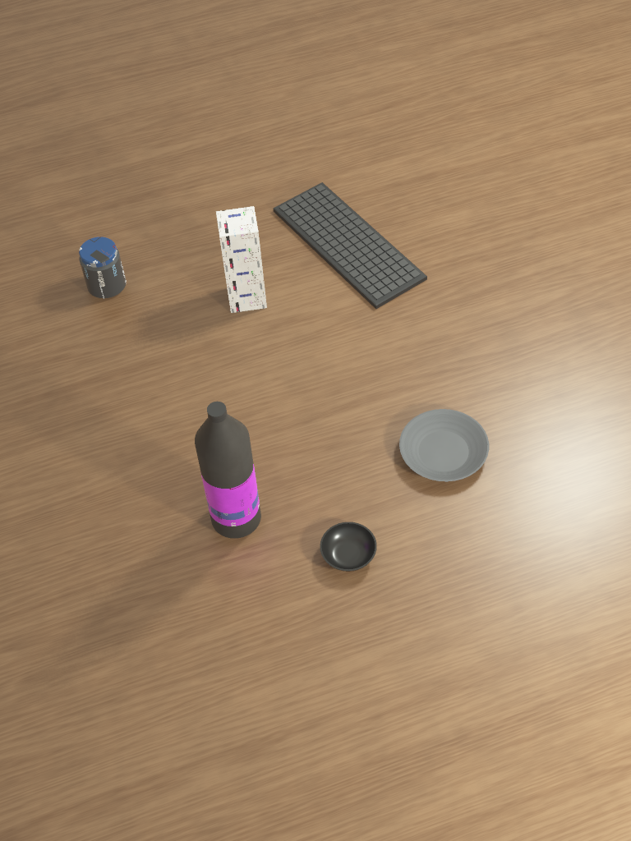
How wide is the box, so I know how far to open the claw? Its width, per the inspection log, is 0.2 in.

About 0.2ft, going by the photo. Is 0.2 in a typo?

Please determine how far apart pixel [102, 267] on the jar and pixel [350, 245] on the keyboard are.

About 1.7ft.

